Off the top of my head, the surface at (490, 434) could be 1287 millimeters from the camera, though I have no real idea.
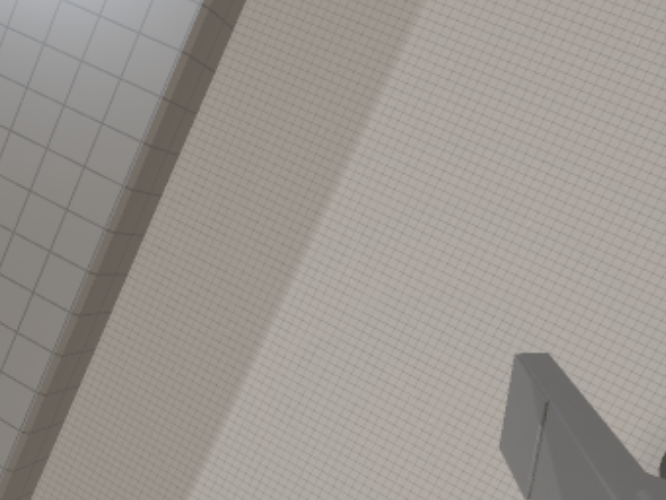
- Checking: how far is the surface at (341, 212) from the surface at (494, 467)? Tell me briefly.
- approx 375 millimeters
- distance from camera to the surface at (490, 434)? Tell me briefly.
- Maybe 1134 millimeters.
